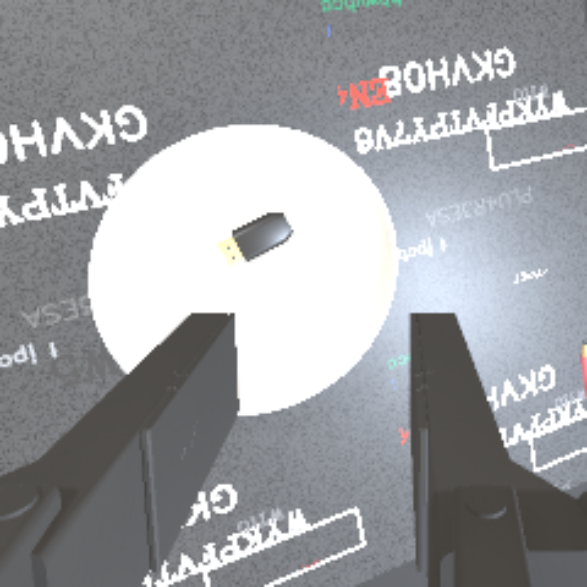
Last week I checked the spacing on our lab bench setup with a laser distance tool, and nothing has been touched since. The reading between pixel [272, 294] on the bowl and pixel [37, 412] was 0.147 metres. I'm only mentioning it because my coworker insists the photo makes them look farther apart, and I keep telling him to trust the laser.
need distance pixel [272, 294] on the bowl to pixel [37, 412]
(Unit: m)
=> 0.147 metres
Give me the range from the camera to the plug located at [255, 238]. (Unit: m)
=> 0.334 metres
